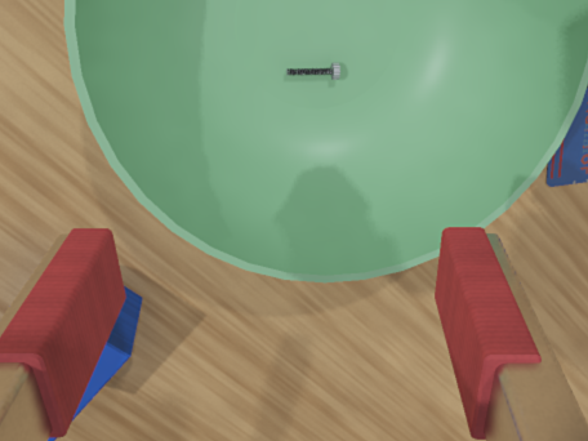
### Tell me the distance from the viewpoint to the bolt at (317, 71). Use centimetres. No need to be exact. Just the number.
24

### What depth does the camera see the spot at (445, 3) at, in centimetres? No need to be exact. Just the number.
24

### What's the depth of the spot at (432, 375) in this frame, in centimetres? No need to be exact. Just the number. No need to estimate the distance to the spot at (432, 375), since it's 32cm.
32

